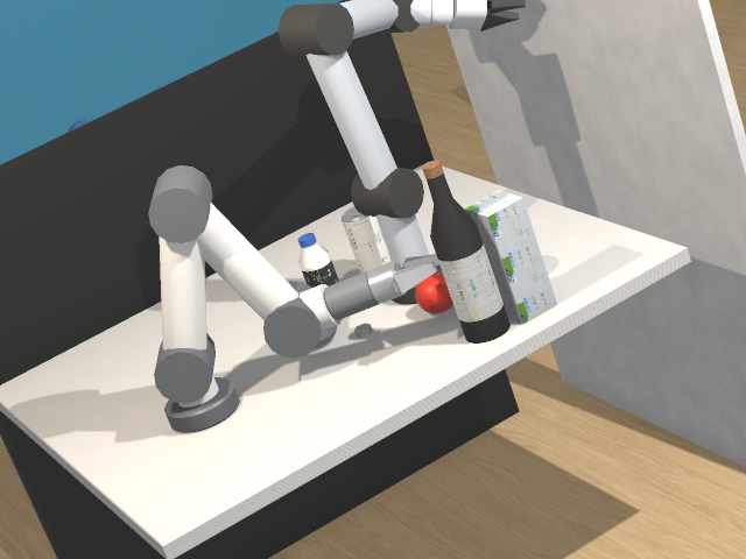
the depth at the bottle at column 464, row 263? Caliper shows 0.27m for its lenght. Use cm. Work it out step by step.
Real span = 27.0 cm (as stated)
Endpoints: (429, 161), (491, 340)
Apparent span = √((491 - 429)² + (340 - 161)²) = 189 px
Focal length ≈ 1990 px
Depth = focal length × real span / apparent span = 1990 × 27.0 / 189 = 284.3 cm
